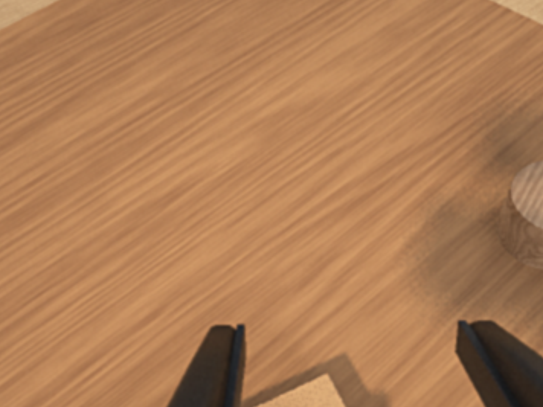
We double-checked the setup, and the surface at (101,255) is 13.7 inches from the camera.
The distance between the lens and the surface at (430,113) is 15.6 inches.
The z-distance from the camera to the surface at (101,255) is 13.7 inches.
